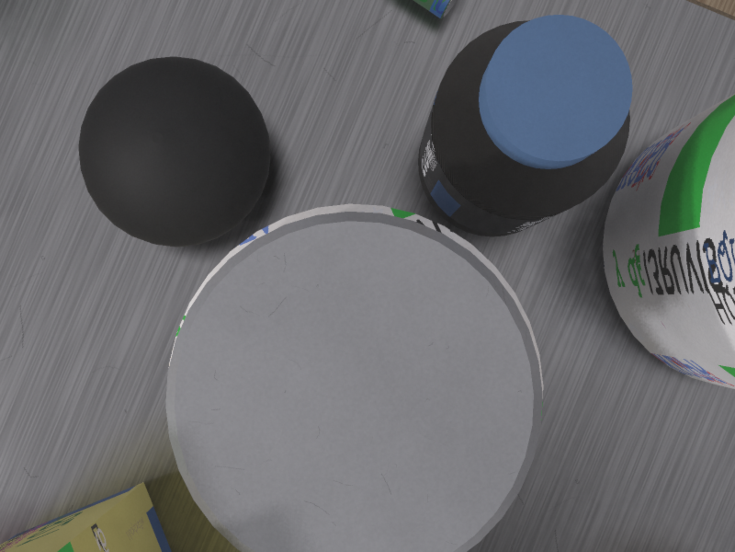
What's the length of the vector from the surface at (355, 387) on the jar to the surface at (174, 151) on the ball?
About 0.106 m.
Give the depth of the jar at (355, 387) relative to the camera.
About 0.201 m.
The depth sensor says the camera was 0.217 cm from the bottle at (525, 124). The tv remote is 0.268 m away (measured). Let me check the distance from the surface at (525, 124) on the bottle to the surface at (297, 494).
About 0.087 m.
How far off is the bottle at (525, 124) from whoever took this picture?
Roughly 0.217 m. The 0.217 cm figure must have the wrong number or unit.
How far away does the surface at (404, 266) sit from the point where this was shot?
About 0.202 m.
